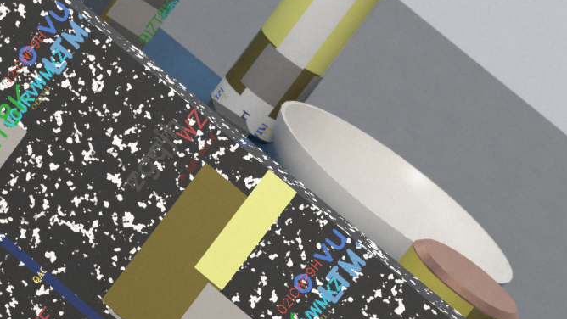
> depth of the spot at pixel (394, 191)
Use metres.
Approx. 2.91 meters
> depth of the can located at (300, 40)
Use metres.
Approx. 2.87 meters
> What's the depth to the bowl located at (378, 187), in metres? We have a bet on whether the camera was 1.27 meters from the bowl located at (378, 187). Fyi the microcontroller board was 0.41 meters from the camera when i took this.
Approx. 2.9 meters
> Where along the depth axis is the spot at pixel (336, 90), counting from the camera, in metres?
Approx. 6.37 meters
